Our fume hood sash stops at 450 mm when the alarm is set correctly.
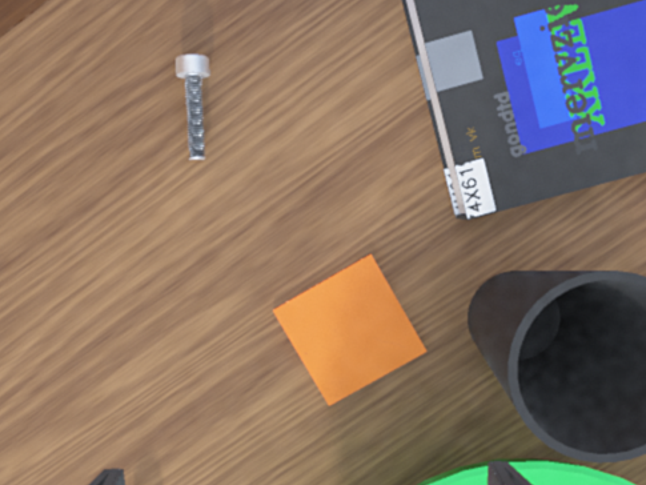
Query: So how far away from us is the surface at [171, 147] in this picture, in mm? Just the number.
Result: 291
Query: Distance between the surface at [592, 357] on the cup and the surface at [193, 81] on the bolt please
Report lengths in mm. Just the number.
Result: 212
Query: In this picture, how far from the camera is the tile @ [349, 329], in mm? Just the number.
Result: 294
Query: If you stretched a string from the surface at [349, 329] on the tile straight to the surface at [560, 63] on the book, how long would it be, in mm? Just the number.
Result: 150
